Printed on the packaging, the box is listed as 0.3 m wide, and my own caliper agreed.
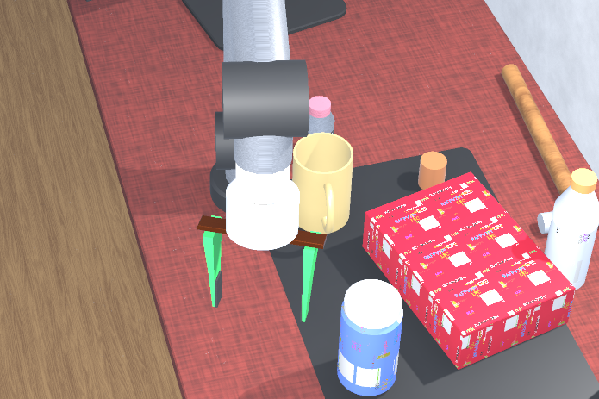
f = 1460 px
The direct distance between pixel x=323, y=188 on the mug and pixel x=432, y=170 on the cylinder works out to 0.2 m.
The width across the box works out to 0.3 m.
